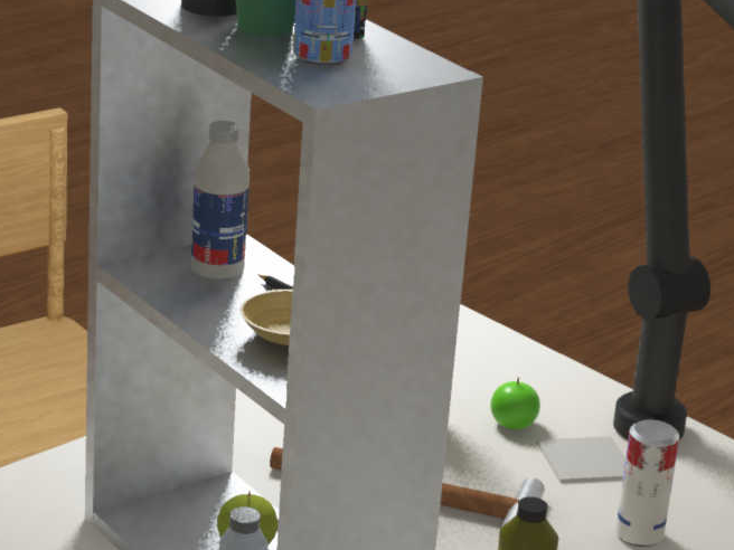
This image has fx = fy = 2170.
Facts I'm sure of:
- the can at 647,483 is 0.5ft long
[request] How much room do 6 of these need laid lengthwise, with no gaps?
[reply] 3ft
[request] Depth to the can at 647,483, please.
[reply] 8.3ft
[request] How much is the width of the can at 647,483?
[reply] 0.2ft
